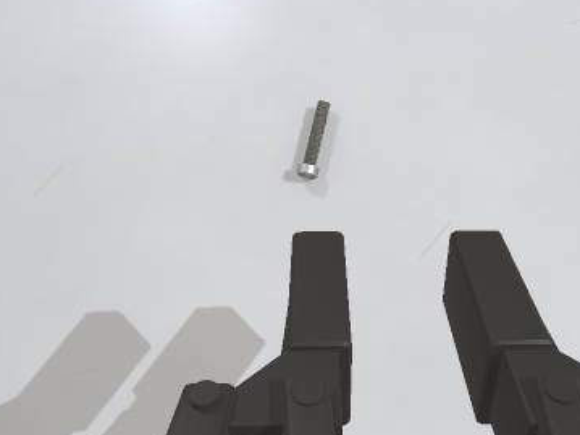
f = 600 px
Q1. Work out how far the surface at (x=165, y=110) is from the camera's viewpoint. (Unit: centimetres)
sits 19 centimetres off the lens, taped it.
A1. 19 centimetres

